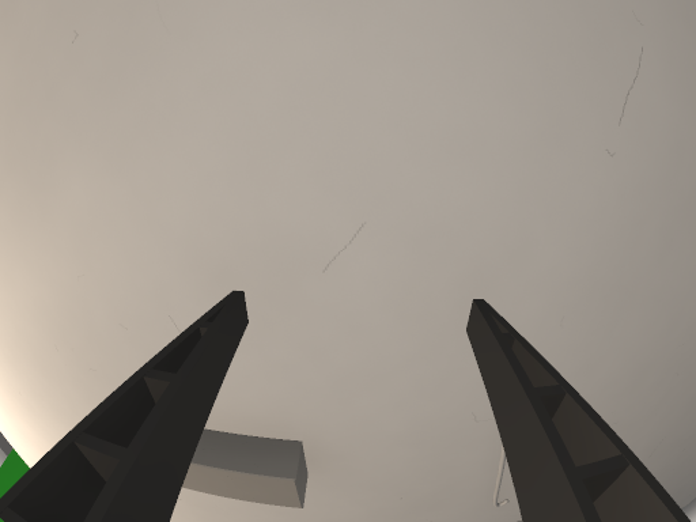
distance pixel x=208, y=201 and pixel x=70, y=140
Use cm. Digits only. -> 7.7
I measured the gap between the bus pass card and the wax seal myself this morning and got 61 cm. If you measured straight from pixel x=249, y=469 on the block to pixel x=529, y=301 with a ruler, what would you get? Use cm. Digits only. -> 16.5
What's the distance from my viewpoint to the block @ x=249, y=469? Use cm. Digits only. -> 15.6
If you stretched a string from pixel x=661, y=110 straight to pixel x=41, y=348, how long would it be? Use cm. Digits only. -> 38
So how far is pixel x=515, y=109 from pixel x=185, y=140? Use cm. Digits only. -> 11.8
